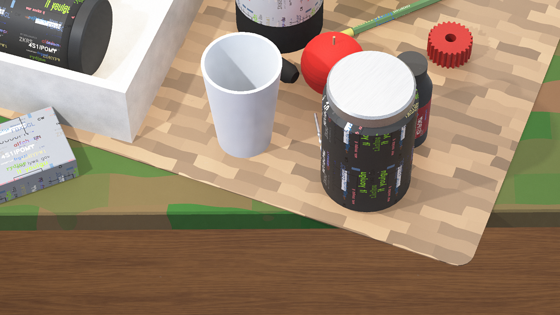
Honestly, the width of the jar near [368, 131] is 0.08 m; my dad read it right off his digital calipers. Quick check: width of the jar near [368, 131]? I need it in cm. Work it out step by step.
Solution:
True size: about 8.0 cm, as given
No estimate is needed, so the answer is 8.0 cm.
